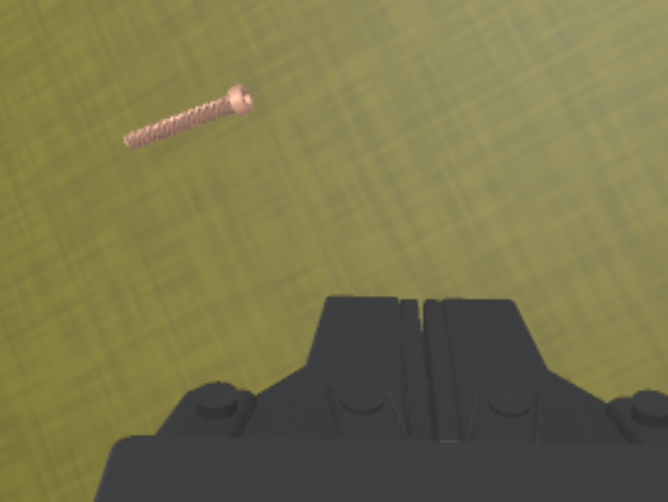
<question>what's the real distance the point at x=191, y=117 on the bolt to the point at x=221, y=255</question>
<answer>2.2 centimetres</answer>
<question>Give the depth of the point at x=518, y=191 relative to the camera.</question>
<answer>15.4 centimetres</answer>
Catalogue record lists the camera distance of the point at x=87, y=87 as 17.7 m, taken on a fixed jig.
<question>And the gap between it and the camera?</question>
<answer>I think there's been a mix-up: it looks like 17.7 centimetres, not 17.7 m.</answer>
